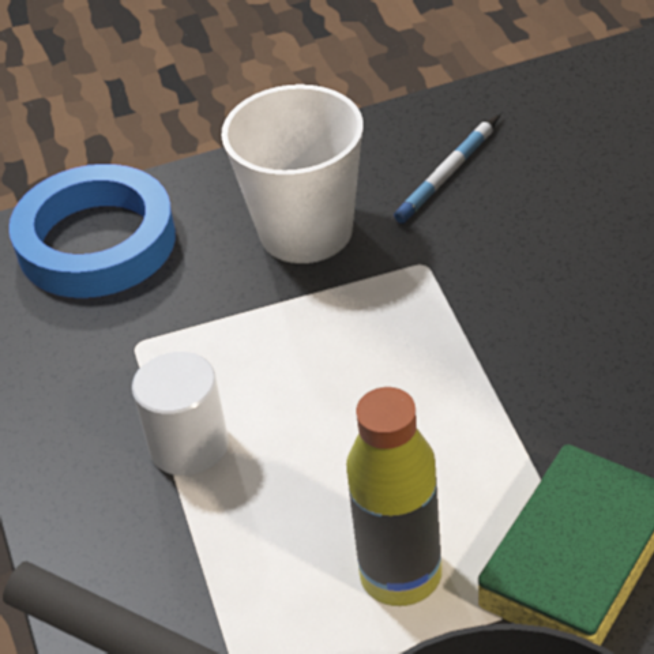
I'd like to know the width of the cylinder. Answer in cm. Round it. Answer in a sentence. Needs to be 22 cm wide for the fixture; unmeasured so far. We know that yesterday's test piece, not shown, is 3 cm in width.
The span of the cylinder from edge to edge is 5 cm.

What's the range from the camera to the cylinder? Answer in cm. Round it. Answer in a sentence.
The cylinder is at a depth of 88 cm.

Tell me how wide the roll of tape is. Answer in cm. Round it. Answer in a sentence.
The span of the roll of tape from edge to edge is 11 cm.

